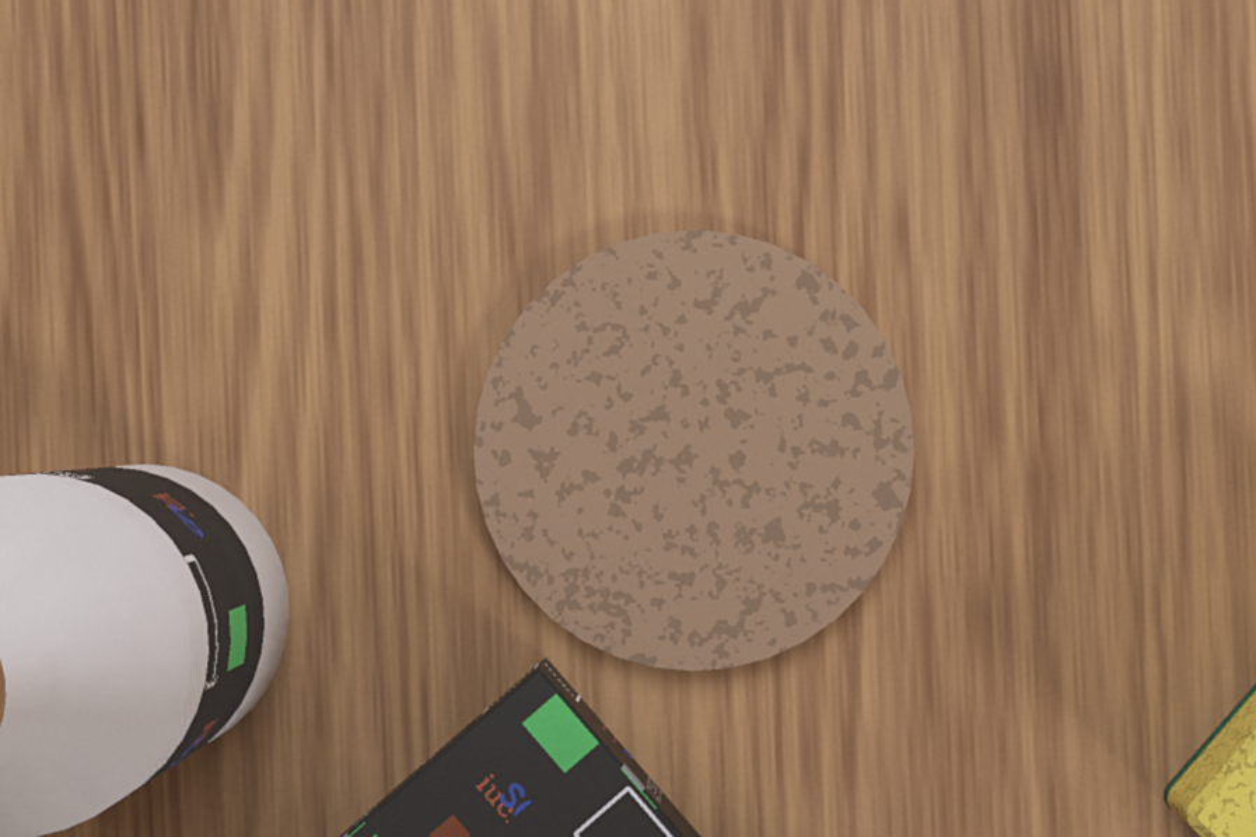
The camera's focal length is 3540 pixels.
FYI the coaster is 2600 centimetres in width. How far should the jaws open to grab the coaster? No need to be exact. Roughly 9 centimetres. The 2600 centimetres figure must have the wrong number or unit.
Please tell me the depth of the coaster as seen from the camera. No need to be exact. about 72 centimetres
